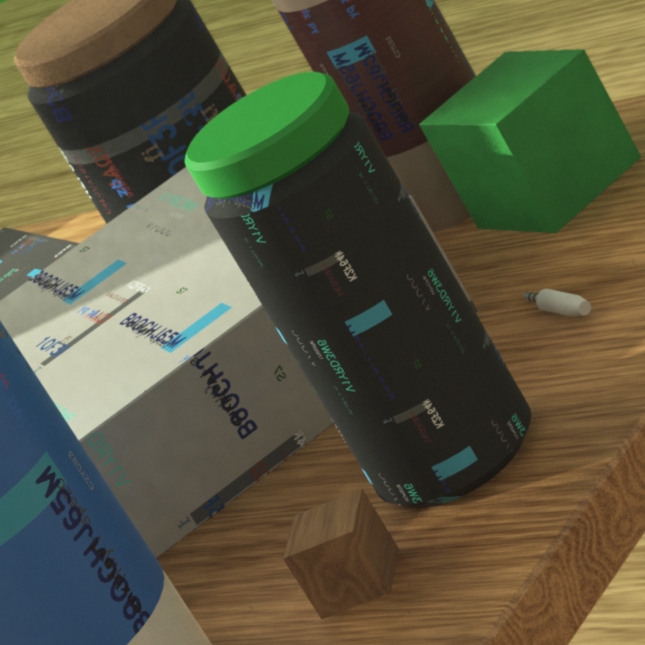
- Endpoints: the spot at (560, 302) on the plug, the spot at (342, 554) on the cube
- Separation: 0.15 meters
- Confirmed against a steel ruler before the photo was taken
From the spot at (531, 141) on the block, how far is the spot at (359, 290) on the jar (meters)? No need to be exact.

0.19 meters.

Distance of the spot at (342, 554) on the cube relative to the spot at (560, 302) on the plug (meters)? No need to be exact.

0.15 meters.

